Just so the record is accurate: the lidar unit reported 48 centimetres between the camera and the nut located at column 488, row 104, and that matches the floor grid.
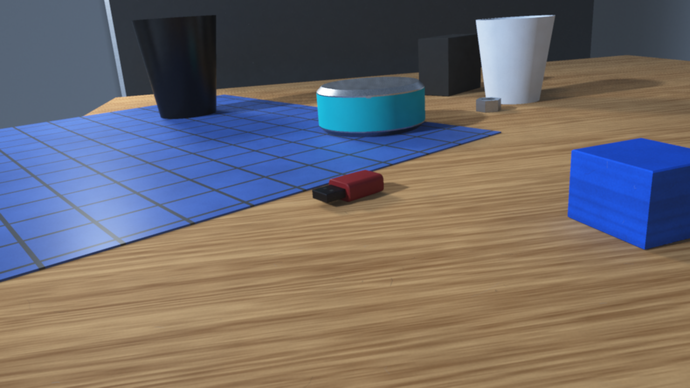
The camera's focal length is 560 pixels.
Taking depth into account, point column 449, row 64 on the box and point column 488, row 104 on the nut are 11 centimetres apart.
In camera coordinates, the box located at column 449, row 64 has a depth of 57 centimetres.
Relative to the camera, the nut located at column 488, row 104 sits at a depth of 48 centimetres.
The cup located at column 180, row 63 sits 53 centimetres from the camera.
